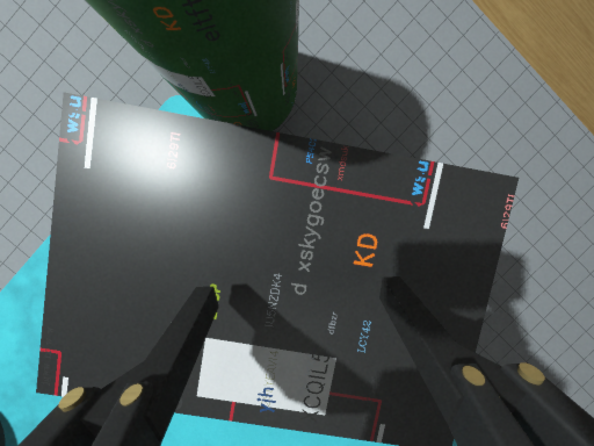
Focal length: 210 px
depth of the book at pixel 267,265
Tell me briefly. The depth is 11.1 centimeters.
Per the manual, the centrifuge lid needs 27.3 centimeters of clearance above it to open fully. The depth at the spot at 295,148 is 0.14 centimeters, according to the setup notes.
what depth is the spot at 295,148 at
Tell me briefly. It looks closer to 10.7 centimeters, so I'd double-check that 0.14 centimeters.
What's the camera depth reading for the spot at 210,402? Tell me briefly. The depth is 11.6 centimeters.
